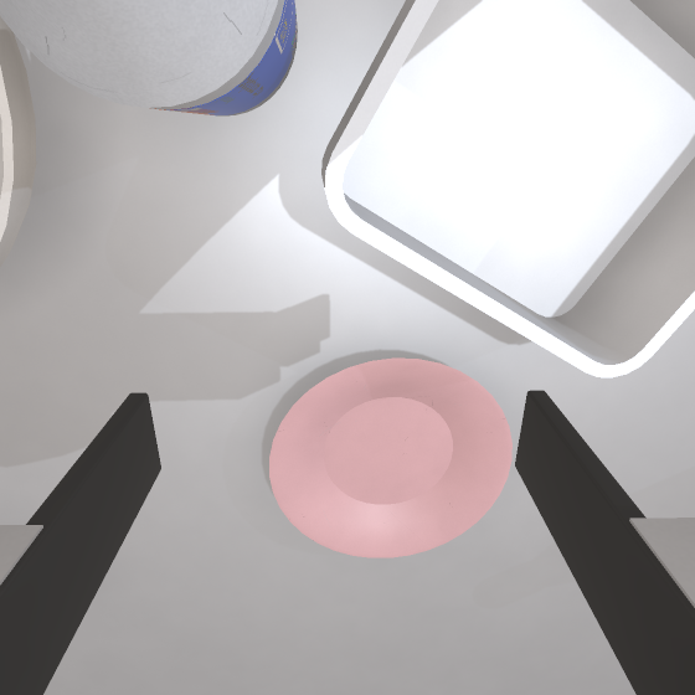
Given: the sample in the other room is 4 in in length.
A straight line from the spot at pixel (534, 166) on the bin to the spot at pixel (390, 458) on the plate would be 7 in long.
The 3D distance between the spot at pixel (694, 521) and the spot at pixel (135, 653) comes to 16 in.
